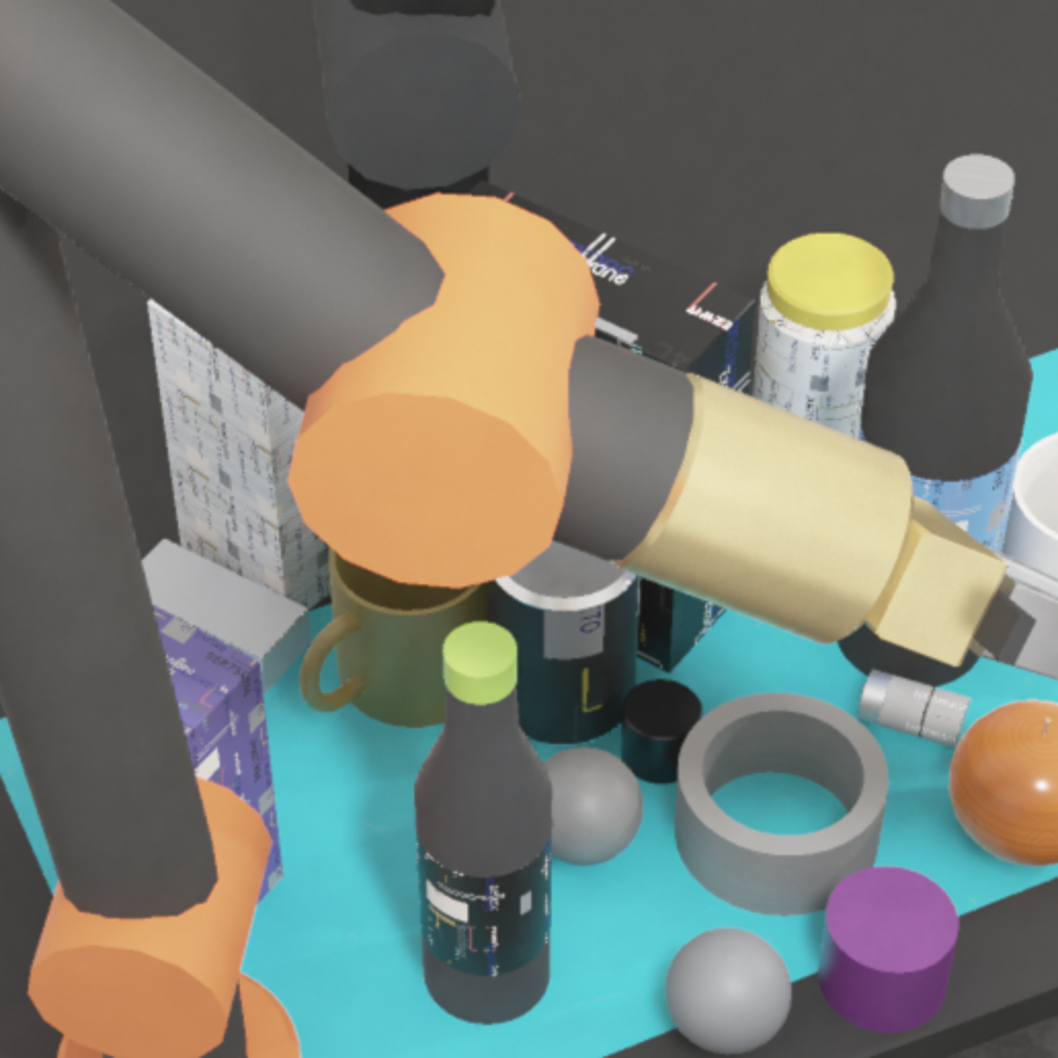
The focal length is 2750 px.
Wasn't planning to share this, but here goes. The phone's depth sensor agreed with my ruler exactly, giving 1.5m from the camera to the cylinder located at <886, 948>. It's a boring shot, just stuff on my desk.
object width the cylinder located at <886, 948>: 0.07m
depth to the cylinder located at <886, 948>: 1.5m
